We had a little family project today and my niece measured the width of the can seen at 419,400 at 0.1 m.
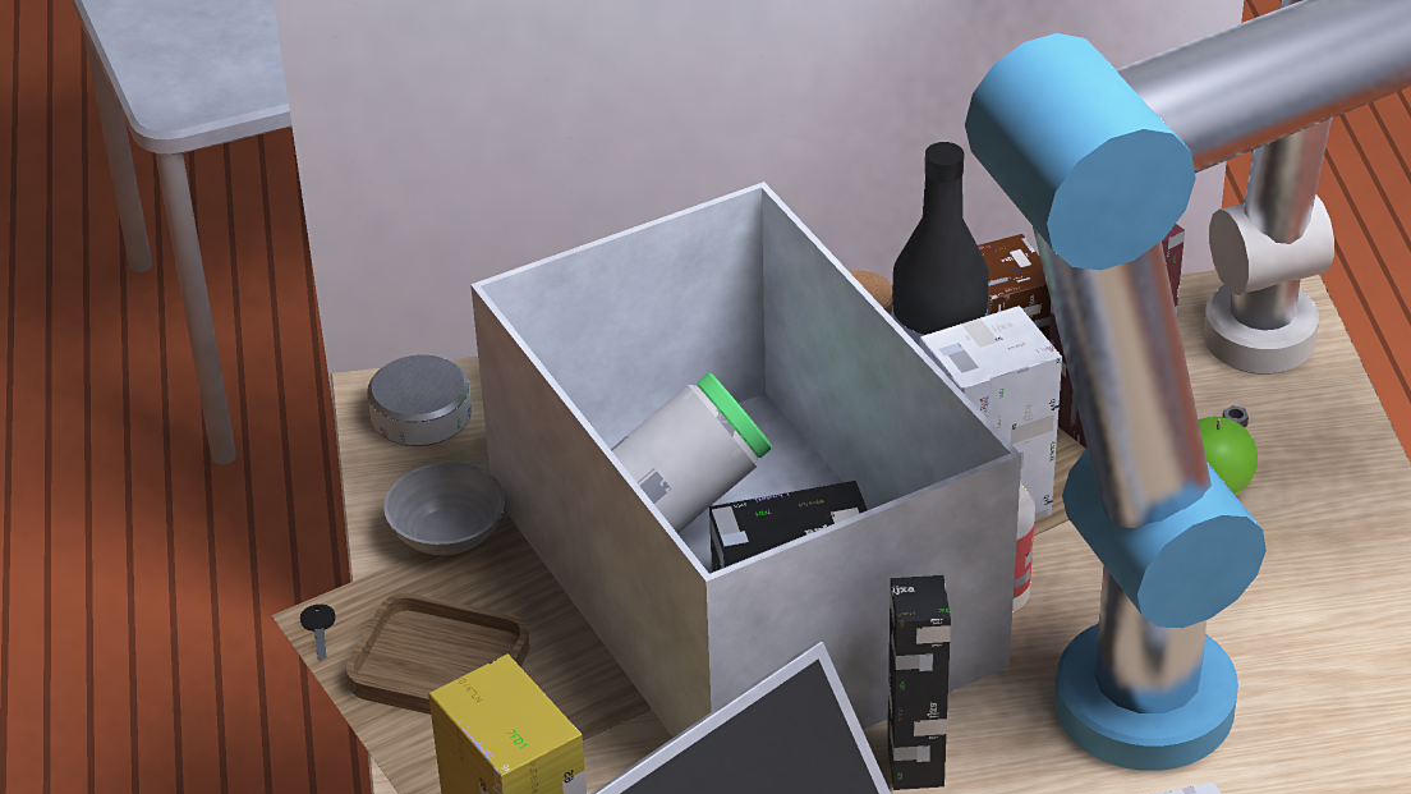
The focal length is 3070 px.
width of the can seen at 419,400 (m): 0.1
